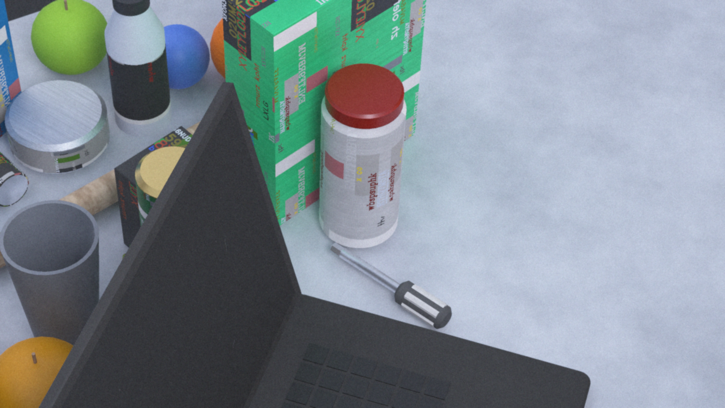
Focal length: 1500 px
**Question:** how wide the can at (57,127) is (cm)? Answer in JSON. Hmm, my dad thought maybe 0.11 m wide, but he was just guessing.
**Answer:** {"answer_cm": 8.3}

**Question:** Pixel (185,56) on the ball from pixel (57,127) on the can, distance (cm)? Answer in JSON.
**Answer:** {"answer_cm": 12.8}

